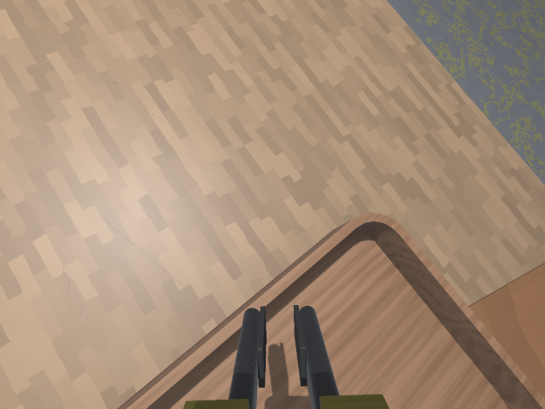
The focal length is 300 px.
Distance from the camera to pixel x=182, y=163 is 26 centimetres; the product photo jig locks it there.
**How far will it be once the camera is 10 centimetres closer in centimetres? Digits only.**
16

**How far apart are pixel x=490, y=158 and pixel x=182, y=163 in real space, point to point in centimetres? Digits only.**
34

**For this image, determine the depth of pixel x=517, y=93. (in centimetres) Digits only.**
165

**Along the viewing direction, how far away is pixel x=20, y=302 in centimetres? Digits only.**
21

